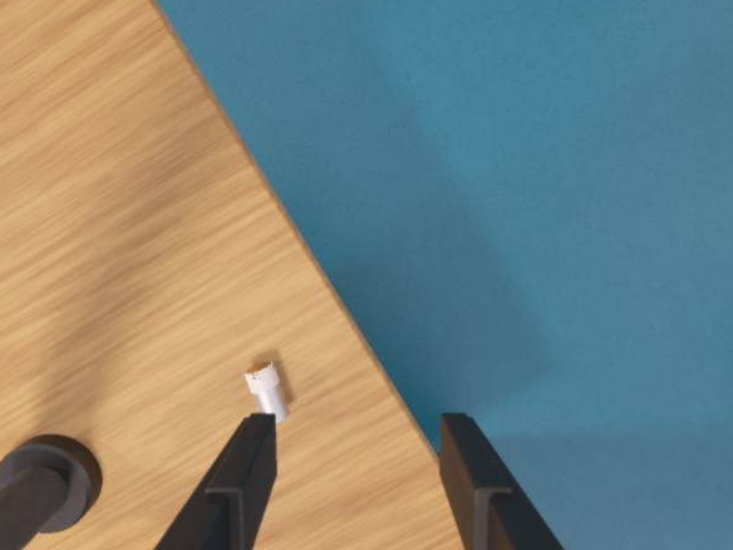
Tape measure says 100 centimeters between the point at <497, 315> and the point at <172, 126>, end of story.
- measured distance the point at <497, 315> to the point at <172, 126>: 100 centimeters
